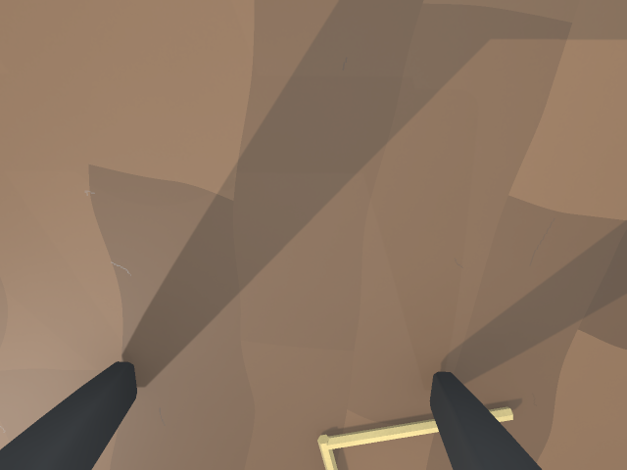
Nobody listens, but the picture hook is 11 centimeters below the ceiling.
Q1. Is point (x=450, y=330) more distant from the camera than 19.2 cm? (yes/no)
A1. No

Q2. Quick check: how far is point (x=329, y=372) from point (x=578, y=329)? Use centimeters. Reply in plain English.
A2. The straight-line distance between point (x=329, y=372) and point (x=578, y=329) is 8.5 cm.

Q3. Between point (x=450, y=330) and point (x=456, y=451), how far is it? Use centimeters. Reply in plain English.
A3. Measured in 3D, the distance from point (x=456, y=451) to point (x=450, y=330) is 3.6 cm.

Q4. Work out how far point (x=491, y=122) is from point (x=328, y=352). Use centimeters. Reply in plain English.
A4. The distance from point (x=491, y=122) to point (x=328, y=352) is 8.7 cm.

